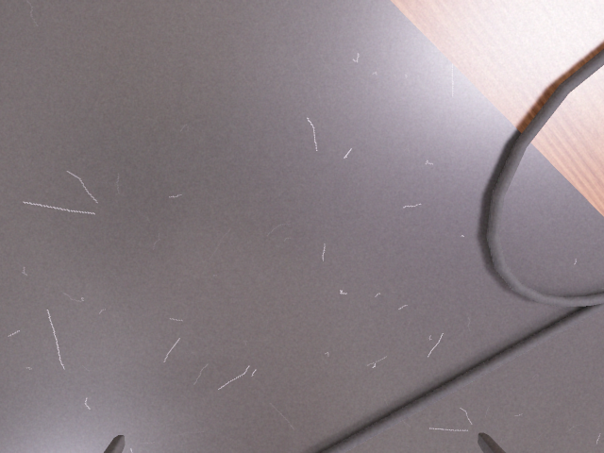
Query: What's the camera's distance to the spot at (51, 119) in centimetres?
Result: 13.9 centimetres
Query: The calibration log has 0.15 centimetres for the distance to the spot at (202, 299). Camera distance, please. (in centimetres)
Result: About 17.3 centimetres, going by the photo. Is 0.15 centimetres a typo?
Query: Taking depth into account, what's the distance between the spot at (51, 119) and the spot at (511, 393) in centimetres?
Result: 23.7 centimetres
